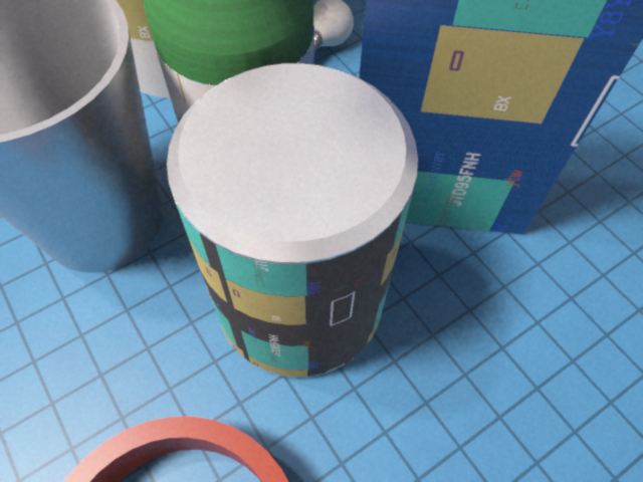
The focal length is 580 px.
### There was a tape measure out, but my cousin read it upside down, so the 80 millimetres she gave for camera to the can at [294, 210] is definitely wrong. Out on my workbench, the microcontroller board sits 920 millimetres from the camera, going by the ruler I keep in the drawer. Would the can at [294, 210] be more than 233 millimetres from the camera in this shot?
no

